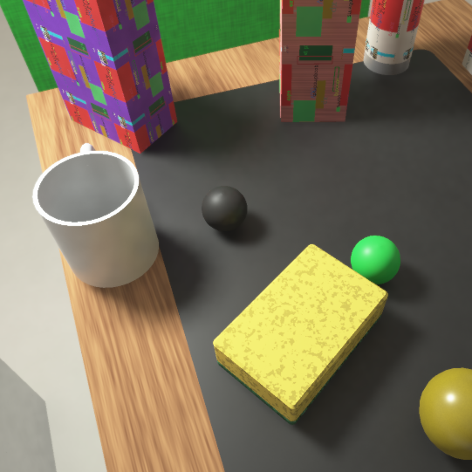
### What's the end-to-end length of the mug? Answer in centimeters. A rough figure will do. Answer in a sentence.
The longest visible dimension of the mug is 11 cm.

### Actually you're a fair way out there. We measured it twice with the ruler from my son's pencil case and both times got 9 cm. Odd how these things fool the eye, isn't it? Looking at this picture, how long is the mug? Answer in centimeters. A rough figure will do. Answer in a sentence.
Along its longest axis, the mug measures 9 cm.

